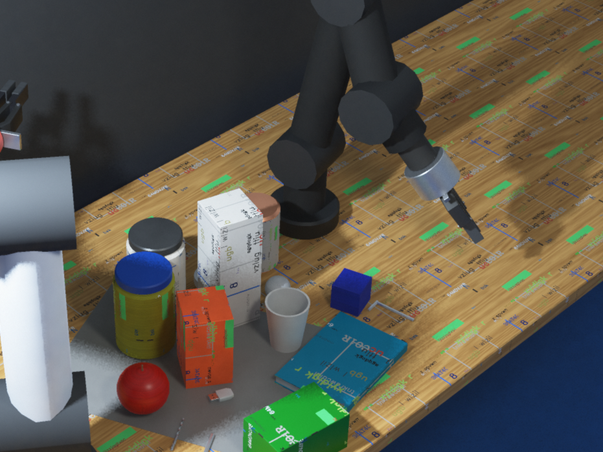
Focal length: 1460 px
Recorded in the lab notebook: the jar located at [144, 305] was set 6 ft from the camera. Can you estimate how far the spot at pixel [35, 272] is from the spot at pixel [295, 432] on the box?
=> 1.4 ft
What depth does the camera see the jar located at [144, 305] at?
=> 6 ft
